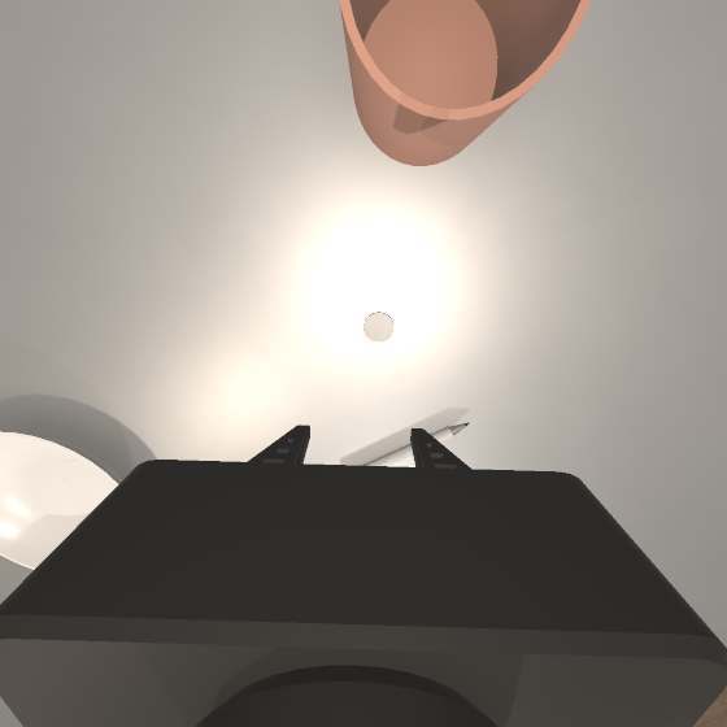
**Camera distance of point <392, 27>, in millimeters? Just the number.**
158

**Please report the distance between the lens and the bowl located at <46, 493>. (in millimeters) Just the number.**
287

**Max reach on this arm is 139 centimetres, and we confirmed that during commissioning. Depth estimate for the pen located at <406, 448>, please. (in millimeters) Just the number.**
253

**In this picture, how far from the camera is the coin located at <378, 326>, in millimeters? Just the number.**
220

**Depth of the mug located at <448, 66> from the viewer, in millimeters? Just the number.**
164

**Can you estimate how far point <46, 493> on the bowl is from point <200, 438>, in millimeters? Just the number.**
164

